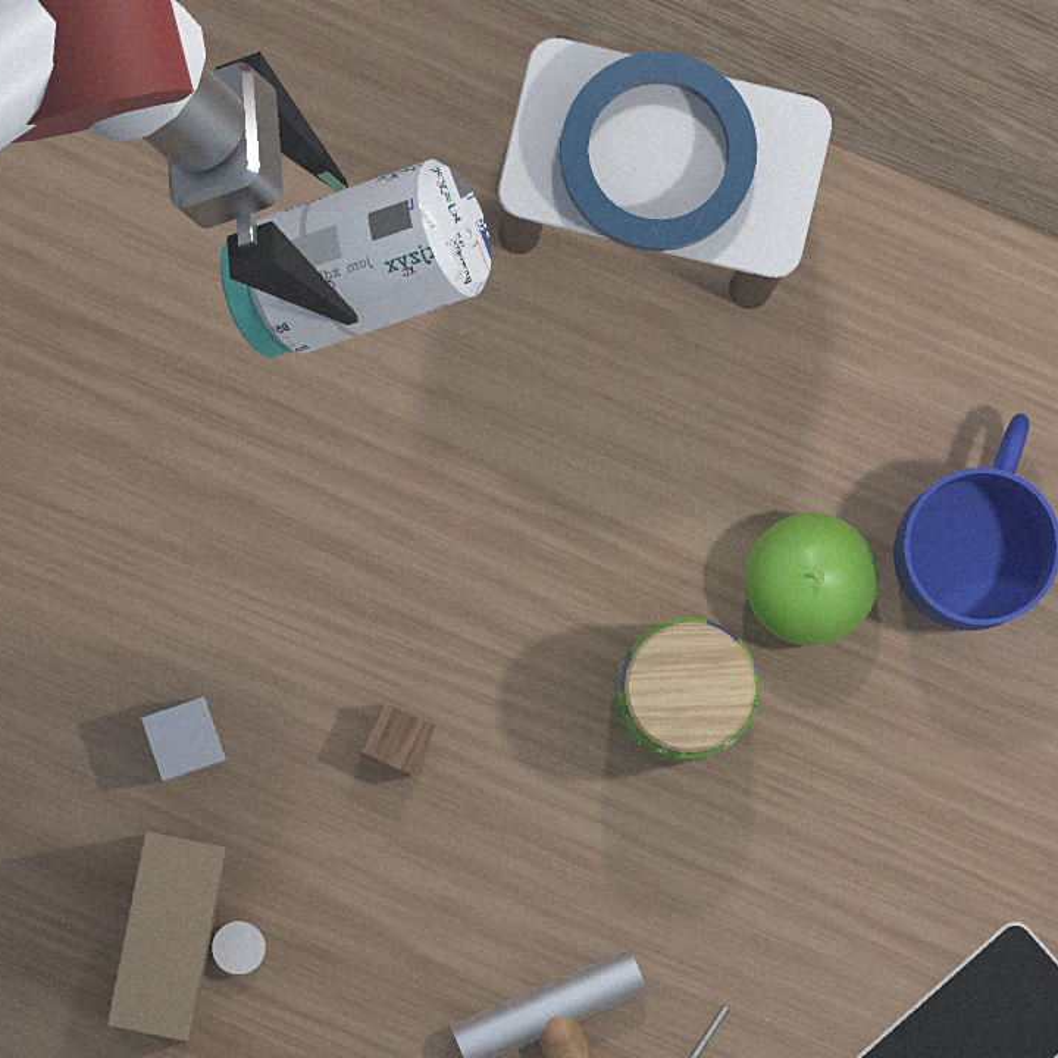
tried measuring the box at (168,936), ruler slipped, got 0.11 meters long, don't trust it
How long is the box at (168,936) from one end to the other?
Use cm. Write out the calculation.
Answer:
Distance from the camera ≈ 427.7 cm
Endpoints: (148, 1034), (186, 839)
Apparent span = √((186 - 148)² + (1034 - 839)²) = 199 px
Focal length ≈ 7720 px
Real span = distance from the camera · apparent span / focal length = 427.7 · 199 / 7720 = 11.0 cm
